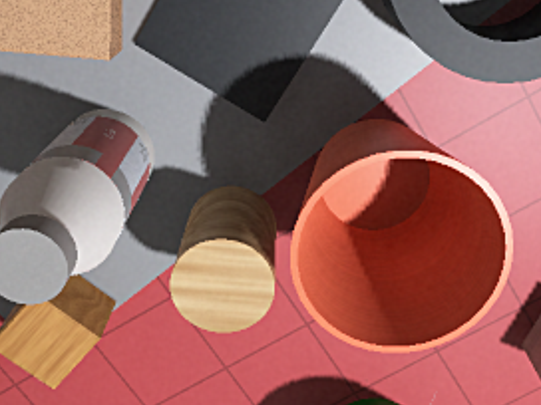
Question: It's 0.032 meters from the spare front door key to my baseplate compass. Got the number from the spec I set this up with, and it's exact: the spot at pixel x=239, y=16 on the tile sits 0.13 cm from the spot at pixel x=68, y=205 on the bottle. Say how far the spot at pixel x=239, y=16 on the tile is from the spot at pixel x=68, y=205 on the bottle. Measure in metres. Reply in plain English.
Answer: I think there's been a mix-up: it looks like 0.133 meters, not 0.13 cm.

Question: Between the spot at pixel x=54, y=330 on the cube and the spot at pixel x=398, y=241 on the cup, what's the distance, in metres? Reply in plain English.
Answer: Straight line: 0.182 meters.

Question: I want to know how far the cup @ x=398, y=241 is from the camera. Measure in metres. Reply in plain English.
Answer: Around 0.388 meters.

